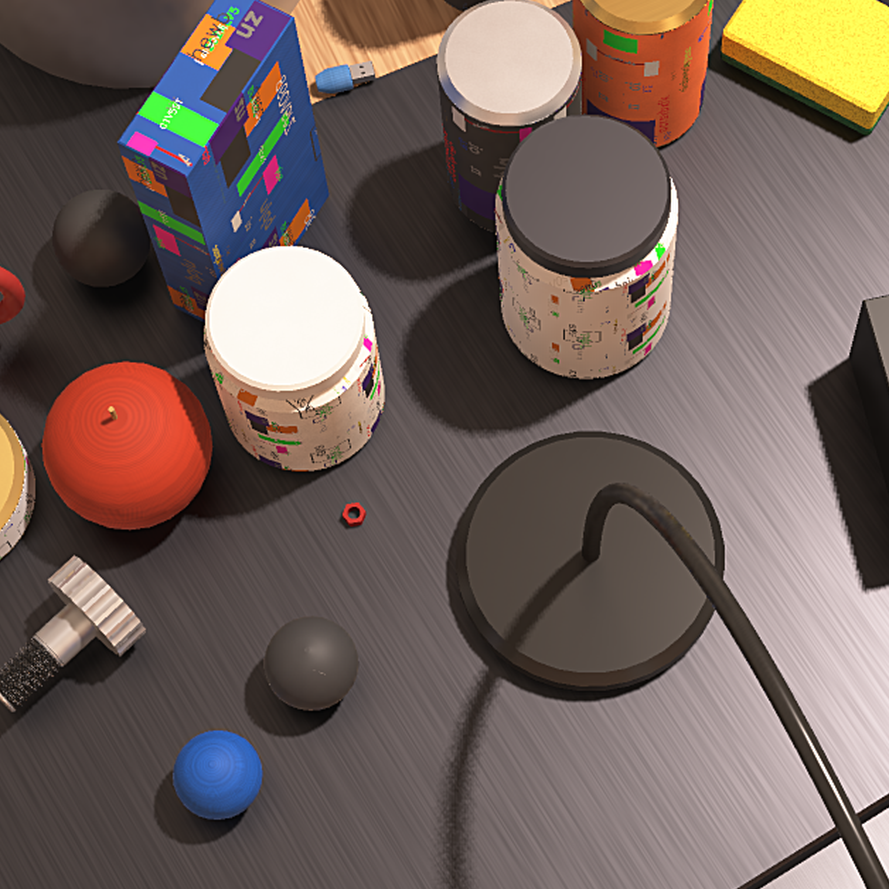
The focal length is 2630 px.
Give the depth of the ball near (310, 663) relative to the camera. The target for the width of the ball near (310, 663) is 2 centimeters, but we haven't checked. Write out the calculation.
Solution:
Physical size ≈ 4.2 cm
Edges: (269, 684), (353, 642)
Size in pixels = √((353 - 269)² + (684 - 642)²) = 94 px
Depth = focal length × physical size / size in pixels = 2630 × 4.2 / 94 = 117.5 cm
